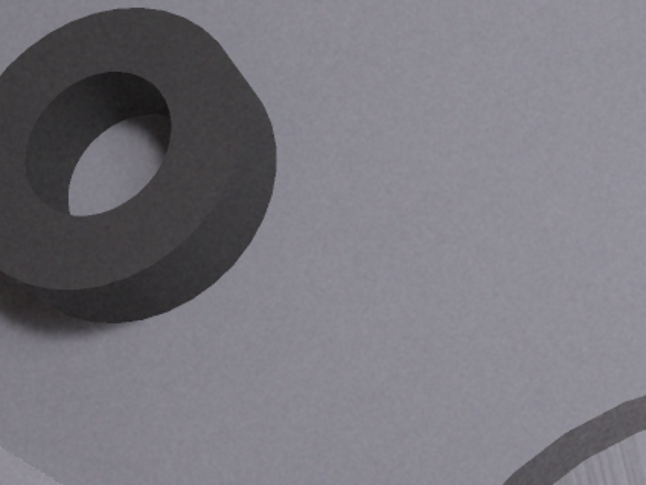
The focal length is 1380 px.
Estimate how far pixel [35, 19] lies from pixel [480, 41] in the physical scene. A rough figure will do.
approximately 11 centimetres

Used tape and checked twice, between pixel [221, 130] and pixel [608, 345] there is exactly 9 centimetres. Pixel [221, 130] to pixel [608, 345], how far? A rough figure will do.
9 centimetres

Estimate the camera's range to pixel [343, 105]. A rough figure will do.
approximately 31 centimetres

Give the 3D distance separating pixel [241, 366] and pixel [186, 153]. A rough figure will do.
approximately 5 centimetres

